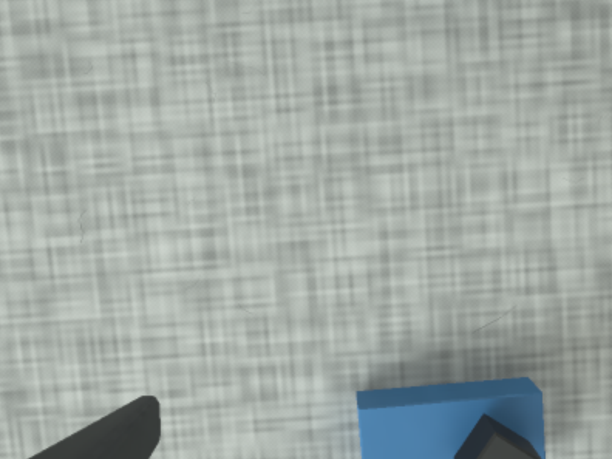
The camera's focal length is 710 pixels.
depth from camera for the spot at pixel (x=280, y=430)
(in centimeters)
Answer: 34
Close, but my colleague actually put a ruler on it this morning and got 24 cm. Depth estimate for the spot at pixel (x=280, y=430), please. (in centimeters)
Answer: 24
